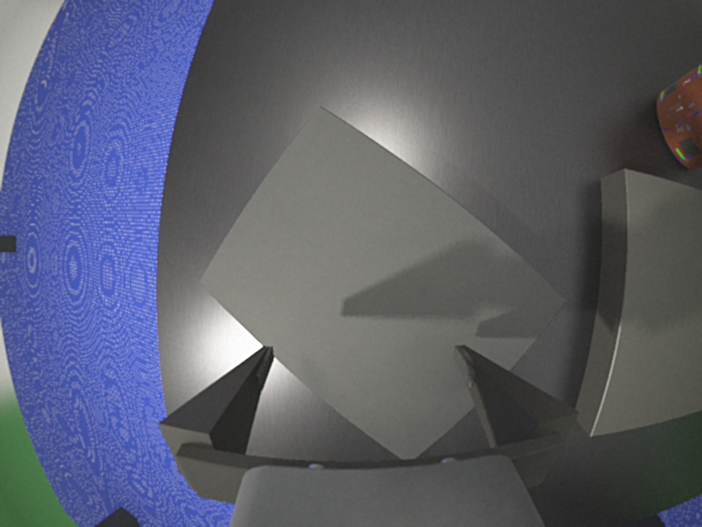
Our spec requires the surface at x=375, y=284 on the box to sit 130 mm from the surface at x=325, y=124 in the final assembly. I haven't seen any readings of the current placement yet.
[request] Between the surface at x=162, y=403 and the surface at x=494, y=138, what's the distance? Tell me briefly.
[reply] roughly 1557 mm
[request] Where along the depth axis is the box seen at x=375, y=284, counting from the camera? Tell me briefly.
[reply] About 169 mm from the camera.
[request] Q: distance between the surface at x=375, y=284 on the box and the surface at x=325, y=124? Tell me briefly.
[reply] 101 mm or so.
